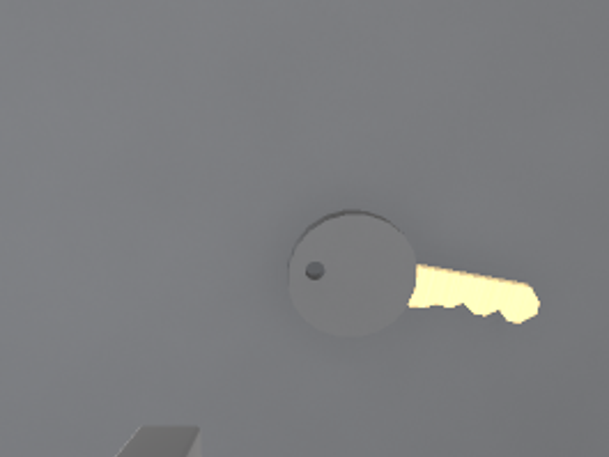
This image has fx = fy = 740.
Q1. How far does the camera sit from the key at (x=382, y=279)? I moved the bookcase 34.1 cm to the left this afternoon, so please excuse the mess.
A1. 15 cm.

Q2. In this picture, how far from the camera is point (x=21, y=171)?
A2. 14.2 cm.

